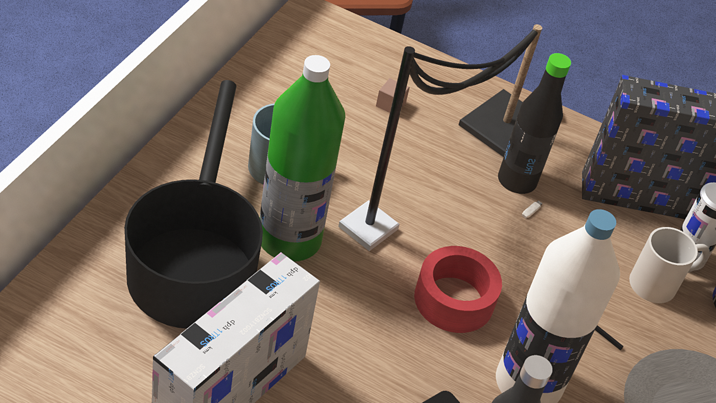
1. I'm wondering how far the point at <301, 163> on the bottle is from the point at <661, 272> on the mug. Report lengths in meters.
0.51 m
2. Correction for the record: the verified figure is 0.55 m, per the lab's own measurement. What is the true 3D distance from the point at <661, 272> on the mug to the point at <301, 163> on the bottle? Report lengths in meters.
0.55 m
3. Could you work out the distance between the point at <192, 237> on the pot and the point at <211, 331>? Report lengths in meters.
0.32 m
